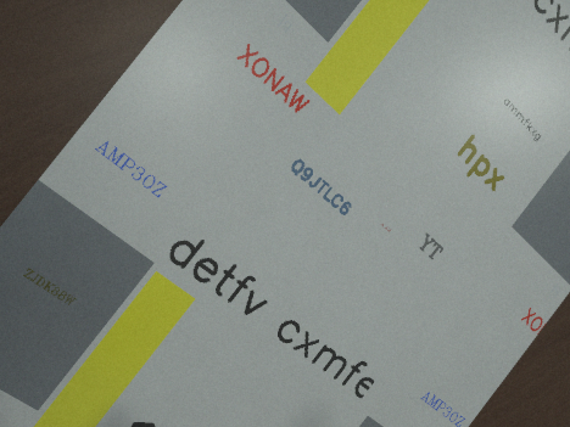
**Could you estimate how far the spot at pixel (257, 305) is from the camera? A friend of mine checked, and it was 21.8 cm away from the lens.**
21.8 cm

